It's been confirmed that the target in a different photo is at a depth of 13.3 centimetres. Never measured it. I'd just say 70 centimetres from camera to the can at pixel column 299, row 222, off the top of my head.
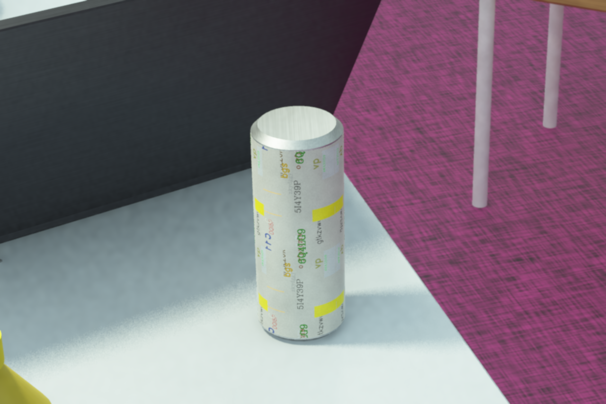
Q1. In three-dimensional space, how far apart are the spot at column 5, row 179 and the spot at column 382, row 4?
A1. 294.6 centimetres.

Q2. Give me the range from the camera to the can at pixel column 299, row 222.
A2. 88.8 centimetres.

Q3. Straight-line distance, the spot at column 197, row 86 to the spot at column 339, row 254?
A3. 16.5 centimetres.

